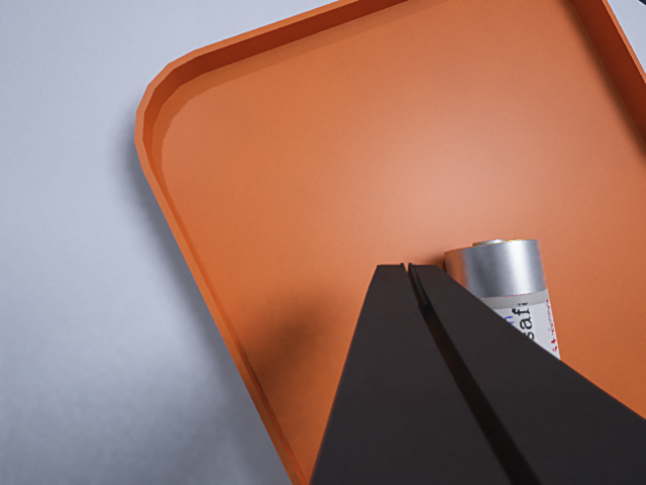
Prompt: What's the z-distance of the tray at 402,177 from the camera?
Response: 12.7 centimeters.

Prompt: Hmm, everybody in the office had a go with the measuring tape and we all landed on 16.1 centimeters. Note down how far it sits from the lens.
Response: 16.1 centimeters.

